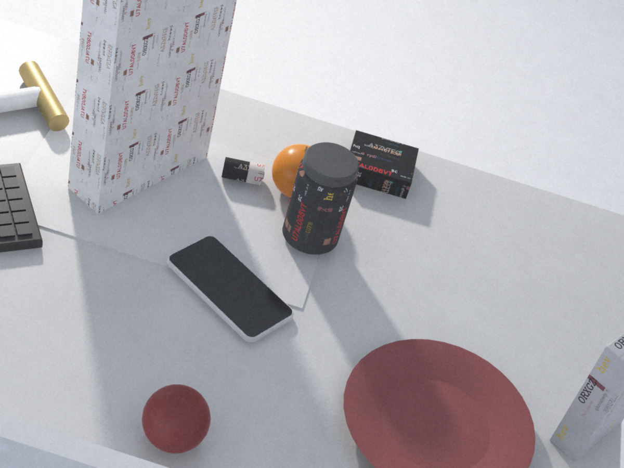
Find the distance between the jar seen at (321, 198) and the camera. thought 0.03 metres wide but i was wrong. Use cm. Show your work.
Real size: about 6.7 cm
Edges: (292, 190), (349, 205)
Apparent size = sqrt((349 - 292)^2 + (205 - 190)^2) = 59 px
Focal length: about 1150 px
Depth = focal length * real size / apparent size = 1150 * 6.7 / 59 = 130.6 cm
